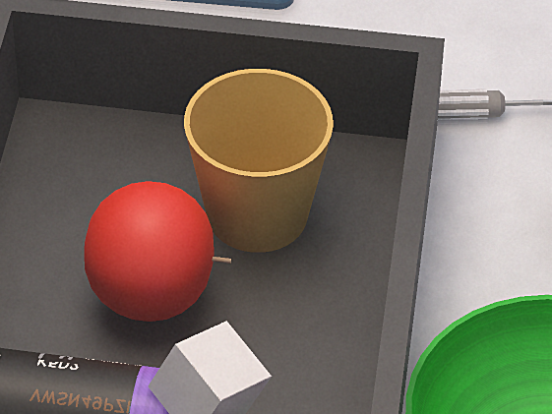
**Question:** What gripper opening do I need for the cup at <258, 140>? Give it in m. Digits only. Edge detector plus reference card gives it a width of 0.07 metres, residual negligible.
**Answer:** 0.07

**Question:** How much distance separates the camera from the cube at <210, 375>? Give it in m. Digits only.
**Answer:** 1.14

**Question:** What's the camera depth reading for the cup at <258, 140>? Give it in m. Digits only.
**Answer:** 1.33

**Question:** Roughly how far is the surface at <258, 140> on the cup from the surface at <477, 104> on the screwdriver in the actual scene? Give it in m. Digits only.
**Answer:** 0.13

